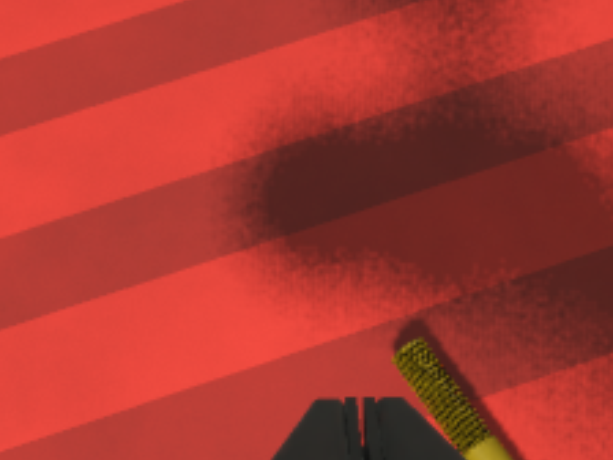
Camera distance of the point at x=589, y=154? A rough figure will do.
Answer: 25 centimeters
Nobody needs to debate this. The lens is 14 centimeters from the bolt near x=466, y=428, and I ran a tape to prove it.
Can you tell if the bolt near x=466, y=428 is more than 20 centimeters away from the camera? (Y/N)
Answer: N
